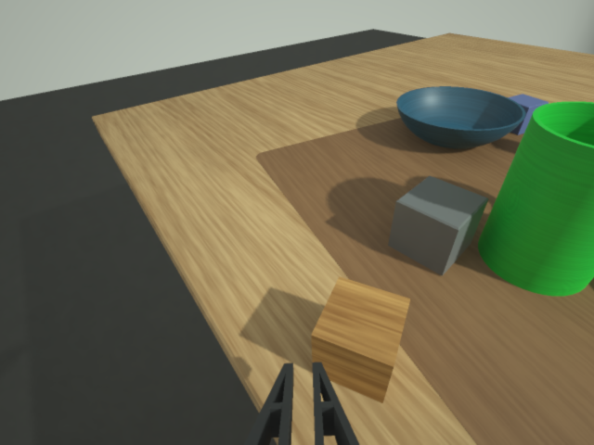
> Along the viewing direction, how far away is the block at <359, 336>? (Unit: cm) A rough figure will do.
16 centimetres
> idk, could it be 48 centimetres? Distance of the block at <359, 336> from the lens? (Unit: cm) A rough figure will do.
16 centimetres
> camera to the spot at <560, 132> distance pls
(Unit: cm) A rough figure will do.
22 centimetres
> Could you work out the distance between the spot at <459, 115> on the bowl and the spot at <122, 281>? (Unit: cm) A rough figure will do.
142 centimetres
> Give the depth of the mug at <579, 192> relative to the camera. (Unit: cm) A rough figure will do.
17 centimetres
